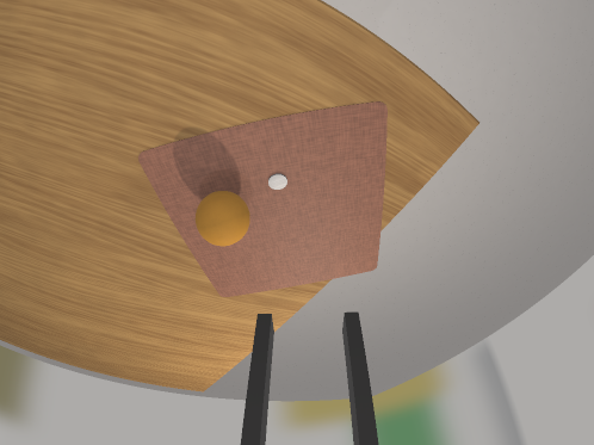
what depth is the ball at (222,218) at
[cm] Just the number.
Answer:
27.2
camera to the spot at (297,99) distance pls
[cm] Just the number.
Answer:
24.9
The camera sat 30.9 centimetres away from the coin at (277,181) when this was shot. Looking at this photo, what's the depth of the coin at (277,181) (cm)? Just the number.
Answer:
30.9
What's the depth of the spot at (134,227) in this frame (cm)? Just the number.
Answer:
33.1
